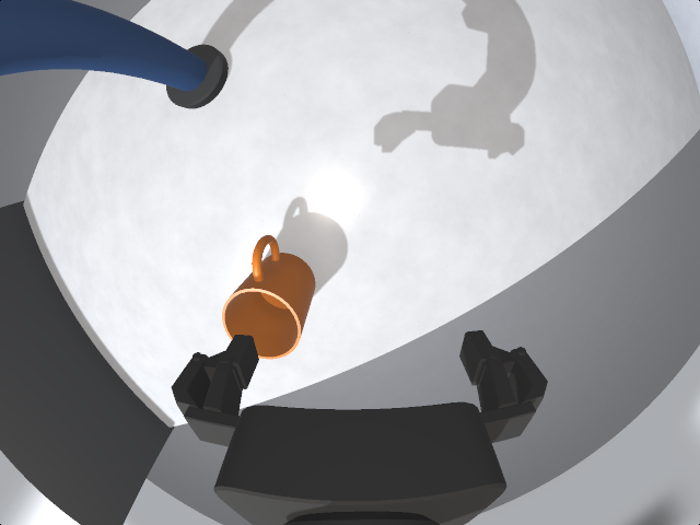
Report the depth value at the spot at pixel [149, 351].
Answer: 16.3 inches
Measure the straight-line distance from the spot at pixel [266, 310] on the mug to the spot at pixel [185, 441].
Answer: 96.1 inches
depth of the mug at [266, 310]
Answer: 13.7 inches
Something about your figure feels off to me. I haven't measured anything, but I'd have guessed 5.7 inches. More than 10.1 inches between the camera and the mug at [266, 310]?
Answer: Yes
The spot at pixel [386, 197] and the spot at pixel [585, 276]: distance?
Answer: 61.7 inches
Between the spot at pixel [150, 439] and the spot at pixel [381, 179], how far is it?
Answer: 29.6 inches
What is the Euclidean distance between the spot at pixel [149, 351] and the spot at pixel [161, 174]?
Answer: 13.6 inches
